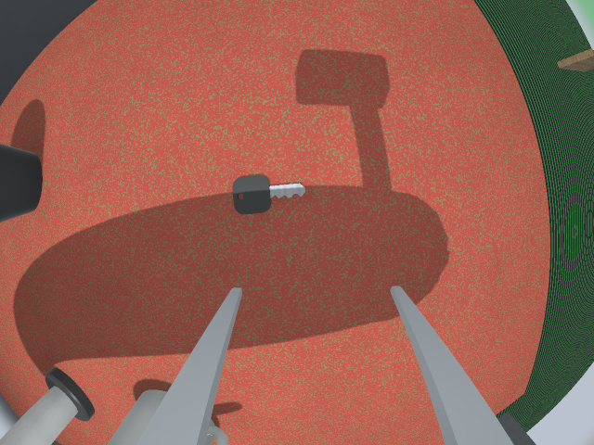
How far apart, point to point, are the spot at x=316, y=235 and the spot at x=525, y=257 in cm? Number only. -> 20.8
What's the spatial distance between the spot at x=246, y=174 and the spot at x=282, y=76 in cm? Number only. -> 7
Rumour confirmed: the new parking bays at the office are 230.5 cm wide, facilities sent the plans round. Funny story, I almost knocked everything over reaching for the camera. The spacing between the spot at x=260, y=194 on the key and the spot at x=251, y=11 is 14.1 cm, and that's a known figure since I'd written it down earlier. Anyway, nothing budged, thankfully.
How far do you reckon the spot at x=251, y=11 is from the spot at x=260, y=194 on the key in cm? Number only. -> 14.1
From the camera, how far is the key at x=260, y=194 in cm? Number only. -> 14.6
